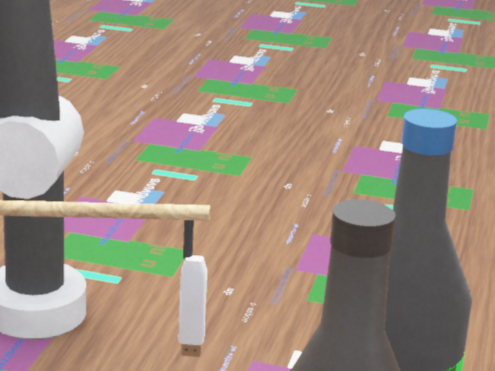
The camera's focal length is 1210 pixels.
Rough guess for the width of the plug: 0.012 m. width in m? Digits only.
0.01
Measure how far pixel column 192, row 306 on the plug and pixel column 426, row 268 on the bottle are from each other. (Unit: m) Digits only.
0.265
